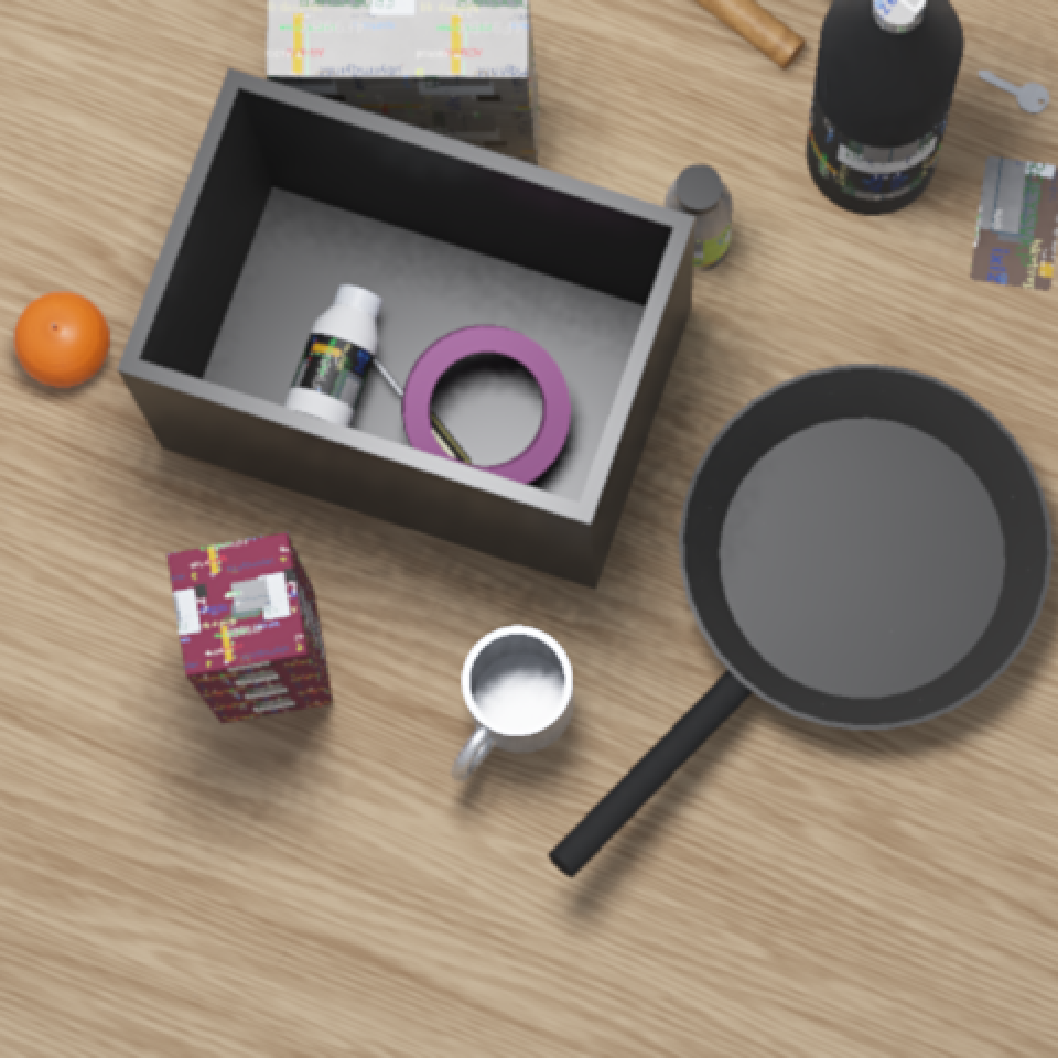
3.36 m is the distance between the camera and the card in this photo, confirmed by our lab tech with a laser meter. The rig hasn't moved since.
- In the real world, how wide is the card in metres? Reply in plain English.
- The physical width of the card comes out to 0.07 m.
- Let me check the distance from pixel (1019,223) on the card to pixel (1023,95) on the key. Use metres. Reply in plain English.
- The vector from pixel (1019,223) on the card to pixel (1023,95) on the key has a length of 0.11 m.
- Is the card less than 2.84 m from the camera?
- no
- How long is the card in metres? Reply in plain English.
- The true length of the card, not its pixel size, is 0.11 m.
